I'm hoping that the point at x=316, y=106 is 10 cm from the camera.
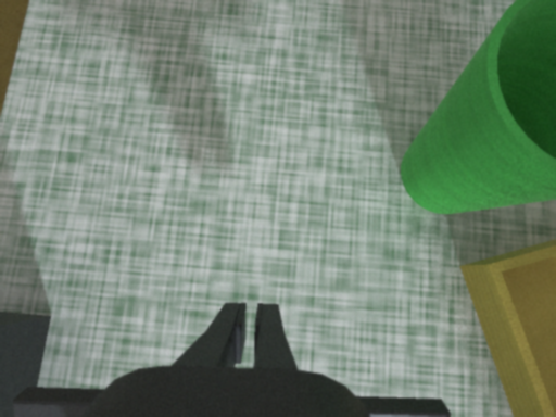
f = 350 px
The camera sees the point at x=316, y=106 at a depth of 21 cm.
